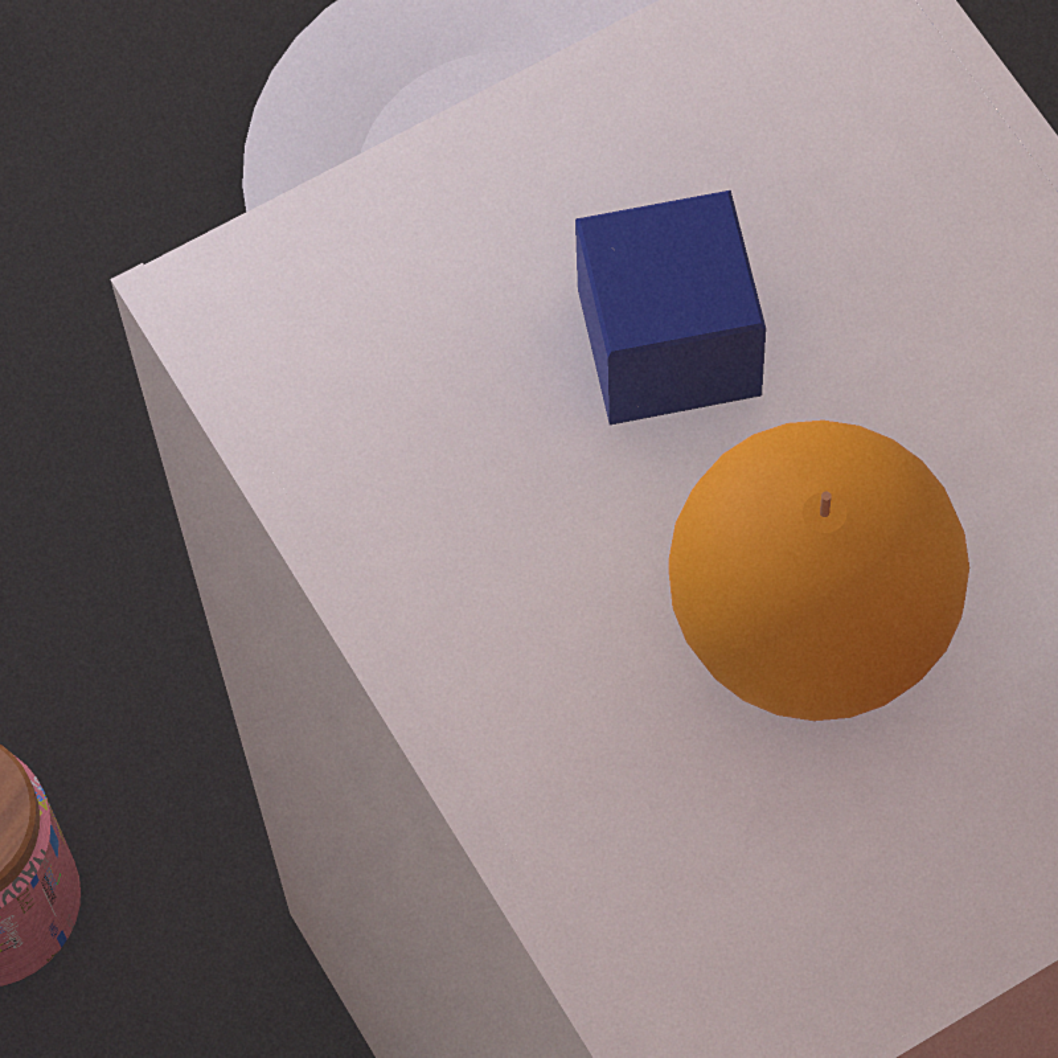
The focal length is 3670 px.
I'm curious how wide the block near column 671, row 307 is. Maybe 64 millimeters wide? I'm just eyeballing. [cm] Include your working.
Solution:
Distance ≈ 98.5 cm
Endpoints: (587, 323), (755, 290)
Span in the image = √((755 - 587)² + (323 - 290)²) = 171 px
Real span = distance × span in the image / focal length = 98.5 × 171 / 3670 = 4.6 cm
